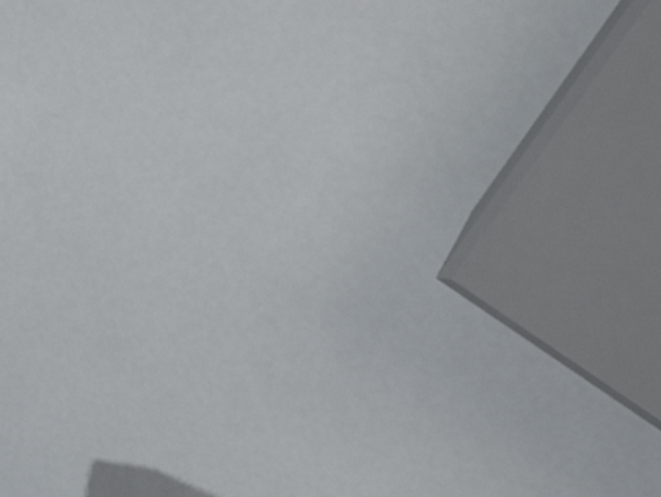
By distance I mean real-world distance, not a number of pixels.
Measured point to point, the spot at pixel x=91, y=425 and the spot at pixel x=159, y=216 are 0.023 m apart.
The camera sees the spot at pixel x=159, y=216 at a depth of 0.1 m.
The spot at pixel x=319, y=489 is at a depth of 0.103 m.
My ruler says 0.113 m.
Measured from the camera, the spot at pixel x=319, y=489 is 0.113 m away.
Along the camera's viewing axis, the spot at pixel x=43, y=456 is 0.12 m out.
